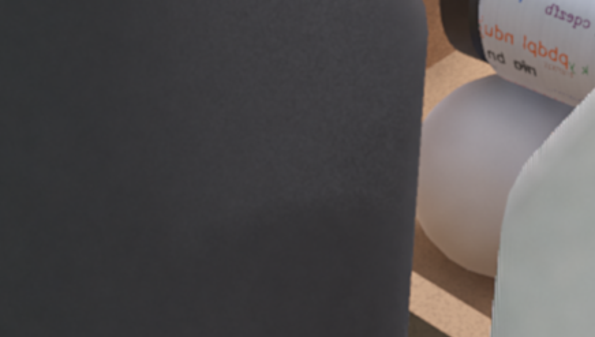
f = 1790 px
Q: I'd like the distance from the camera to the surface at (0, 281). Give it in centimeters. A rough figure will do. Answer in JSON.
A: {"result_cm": 29}
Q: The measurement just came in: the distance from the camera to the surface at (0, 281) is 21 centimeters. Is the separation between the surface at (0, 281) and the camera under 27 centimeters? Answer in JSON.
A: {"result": true}
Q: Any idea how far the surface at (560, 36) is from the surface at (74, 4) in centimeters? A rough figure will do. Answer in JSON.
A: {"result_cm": 20}
